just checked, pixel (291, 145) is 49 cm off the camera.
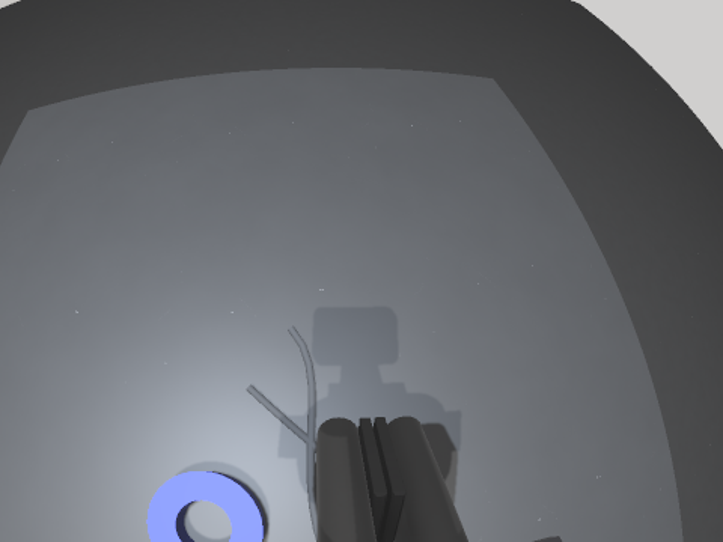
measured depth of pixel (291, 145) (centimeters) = 49
